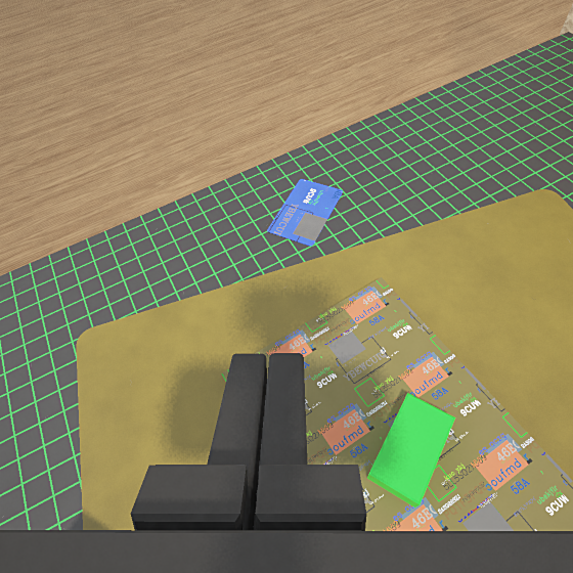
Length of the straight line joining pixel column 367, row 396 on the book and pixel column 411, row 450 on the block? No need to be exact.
Roughly 2 inches in a straight line.
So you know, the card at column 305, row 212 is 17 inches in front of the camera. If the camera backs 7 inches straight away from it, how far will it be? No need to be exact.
That comes to 24 inches.
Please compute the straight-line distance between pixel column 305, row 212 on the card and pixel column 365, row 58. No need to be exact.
It comes to 62 inches.
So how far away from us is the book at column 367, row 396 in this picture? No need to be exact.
The depth is 12 inches.
